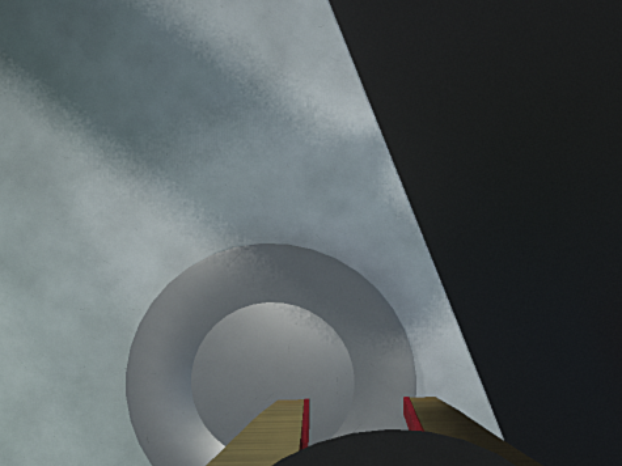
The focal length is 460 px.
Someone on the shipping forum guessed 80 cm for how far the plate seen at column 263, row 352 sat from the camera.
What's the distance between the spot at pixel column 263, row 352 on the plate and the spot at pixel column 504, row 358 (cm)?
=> ~107.3 cm
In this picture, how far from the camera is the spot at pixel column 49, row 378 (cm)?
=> 44.5 cm or so.
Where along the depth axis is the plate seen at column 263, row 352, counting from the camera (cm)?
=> Roughly 43 cm from the viewpoint.
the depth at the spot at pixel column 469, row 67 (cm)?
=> It's roughly 124 cm from the lens.
